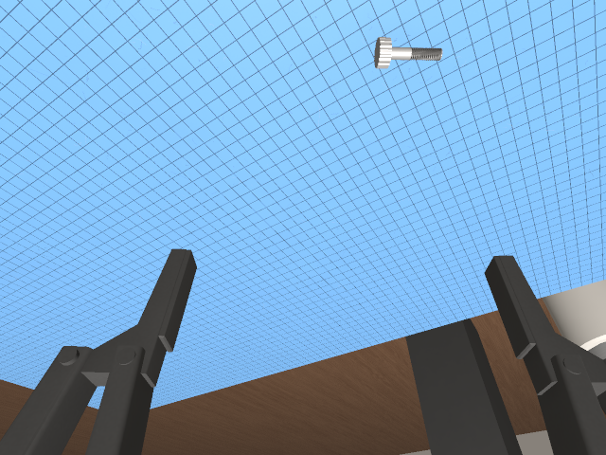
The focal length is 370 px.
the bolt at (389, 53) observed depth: 7.1 inches.
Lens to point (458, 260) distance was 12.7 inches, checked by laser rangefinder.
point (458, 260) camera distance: 12.7 inches.
